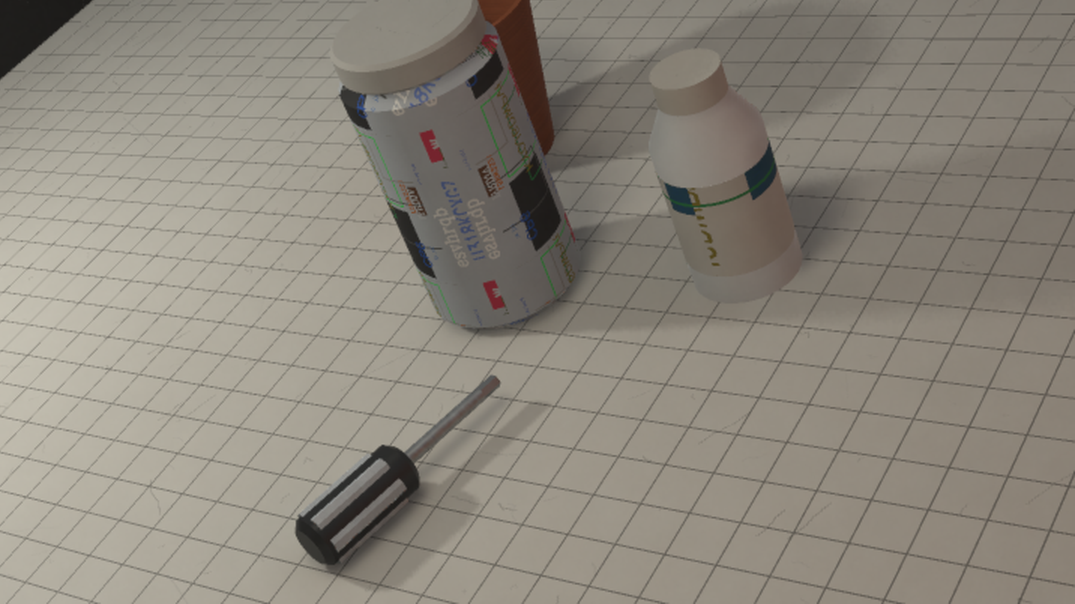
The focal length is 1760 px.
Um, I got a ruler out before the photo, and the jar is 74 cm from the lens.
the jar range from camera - 74 cm.
